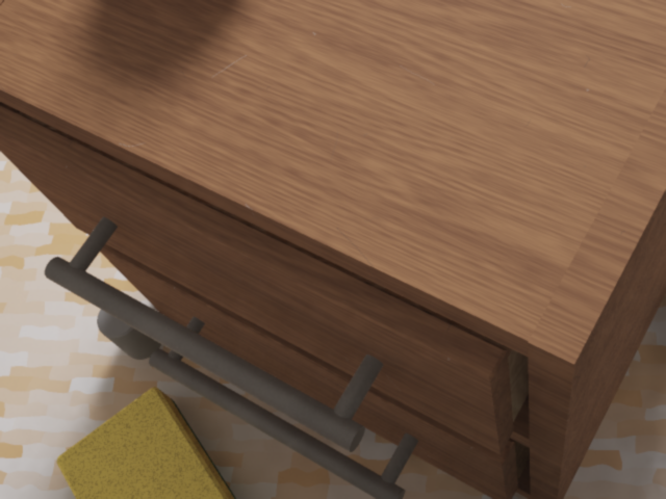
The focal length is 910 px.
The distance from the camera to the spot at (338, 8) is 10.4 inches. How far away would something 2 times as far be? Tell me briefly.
That comes to 20.8 inches.

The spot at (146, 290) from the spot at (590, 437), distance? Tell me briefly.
Straight line: 7.9 inches.

